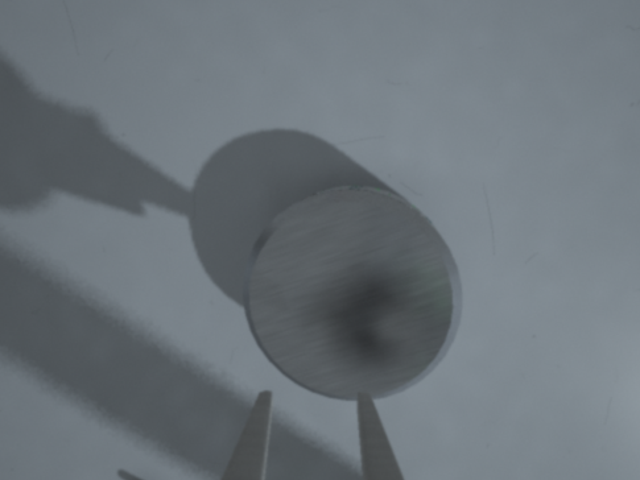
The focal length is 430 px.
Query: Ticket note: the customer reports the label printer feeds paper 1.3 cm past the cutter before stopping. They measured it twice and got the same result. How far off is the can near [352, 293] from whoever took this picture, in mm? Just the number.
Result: 159
